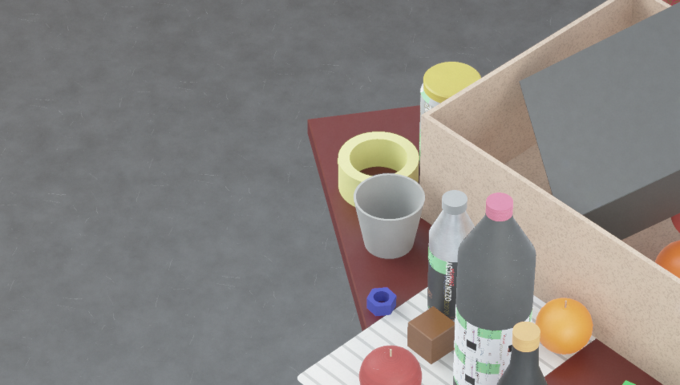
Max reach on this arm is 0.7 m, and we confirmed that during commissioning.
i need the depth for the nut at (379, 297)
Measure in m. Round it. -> 2.8
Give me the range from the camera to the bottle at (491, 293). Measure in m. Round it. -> 2.5
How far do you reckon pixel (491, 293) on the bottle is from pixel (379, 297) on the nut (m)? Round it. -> 0.3
